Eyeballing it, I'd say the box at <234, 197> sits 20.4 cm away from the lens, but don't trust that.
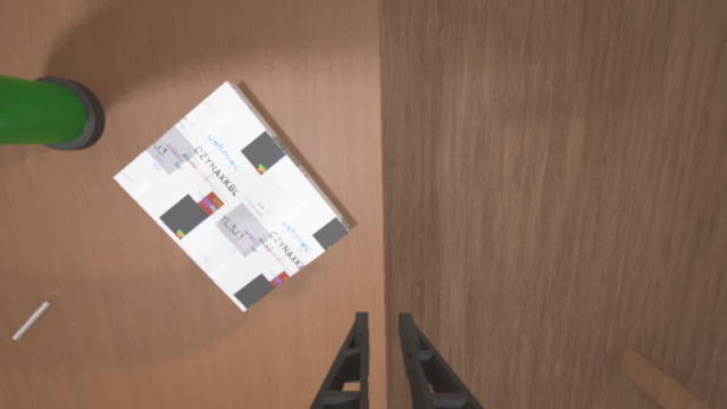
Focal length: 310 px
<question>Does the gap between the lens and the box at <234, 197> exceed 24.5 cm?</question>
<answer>Yes</answer>
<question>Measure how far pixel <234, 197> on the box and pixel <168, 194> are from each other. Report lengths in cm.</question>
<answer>8.3 cm</answer>
